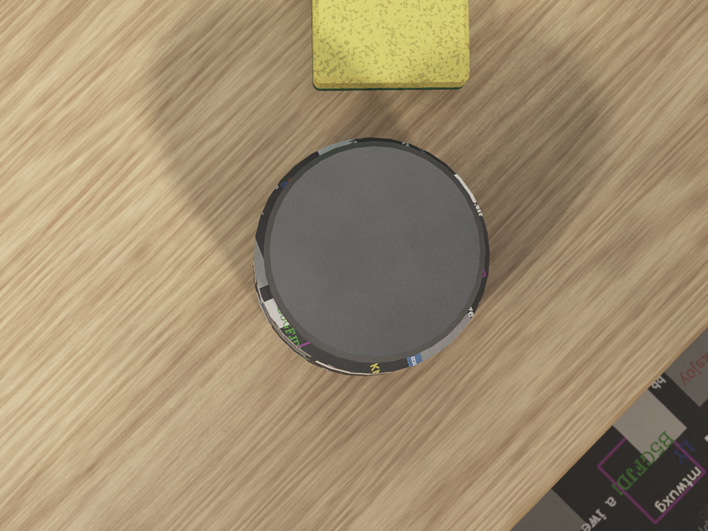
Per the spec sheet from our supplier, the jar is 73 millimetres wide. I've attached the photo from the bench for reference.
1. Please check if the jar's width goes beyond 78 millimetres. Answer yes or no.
No.
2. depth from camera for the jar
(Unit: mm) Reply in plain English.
760 millimetres from the camera.
